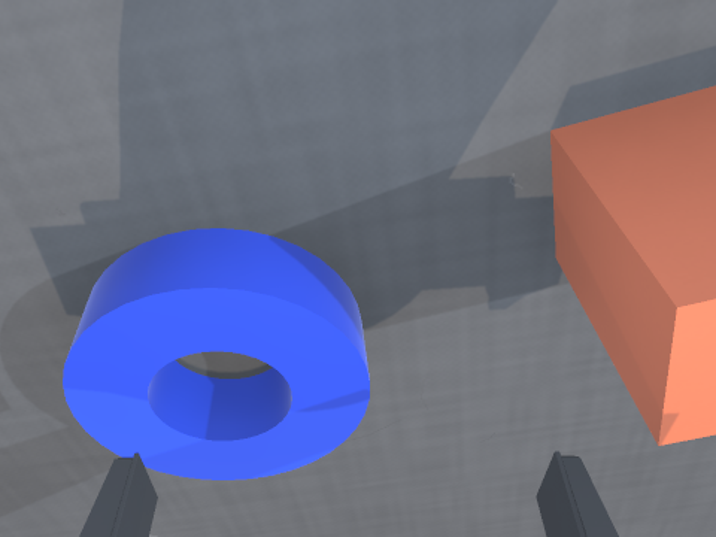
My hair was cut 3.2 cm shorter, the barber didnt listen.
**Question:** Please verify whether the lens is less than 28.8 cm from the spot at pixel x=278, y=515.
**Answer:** yes

